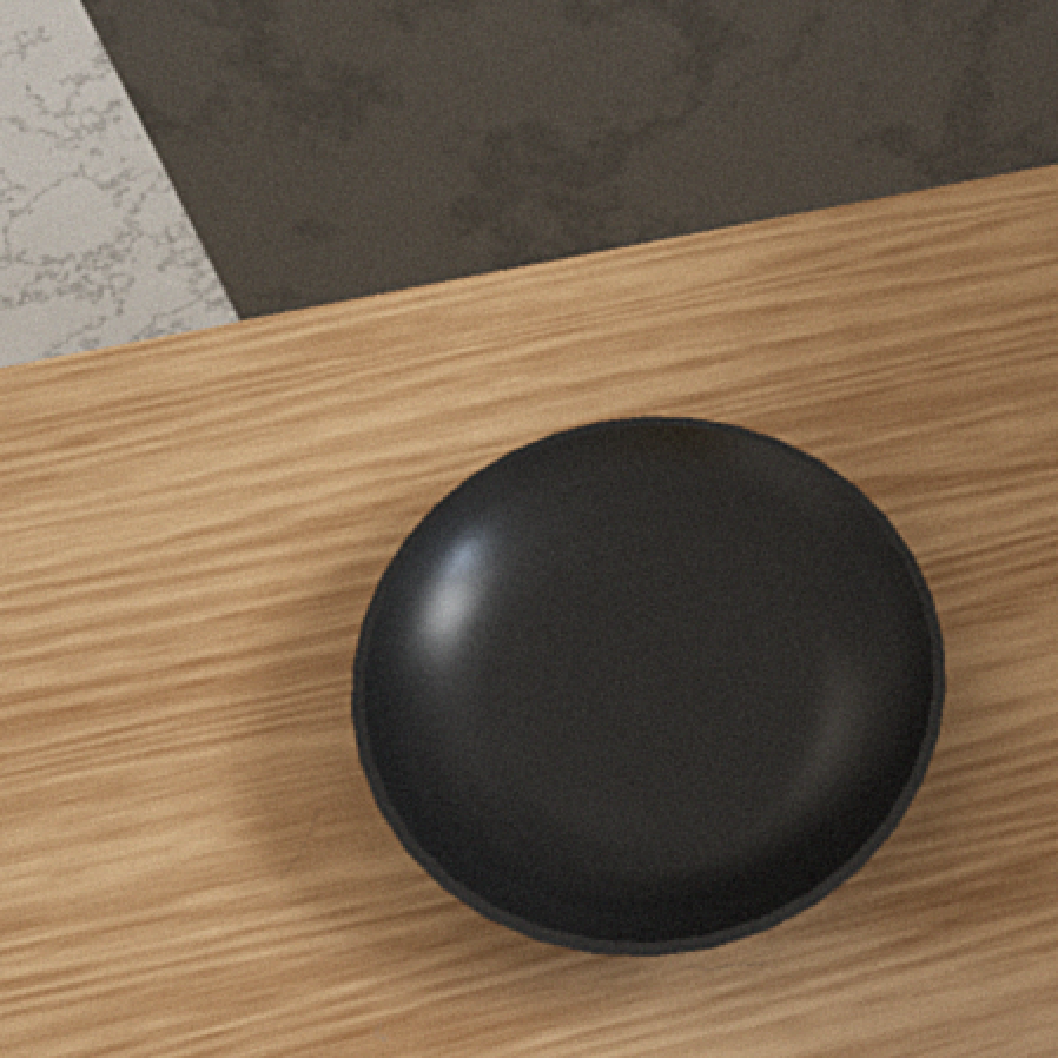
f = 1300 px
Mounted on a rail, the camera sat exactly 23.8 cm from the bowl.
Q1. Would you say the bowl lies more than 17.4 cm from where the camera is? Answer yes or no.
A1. yes

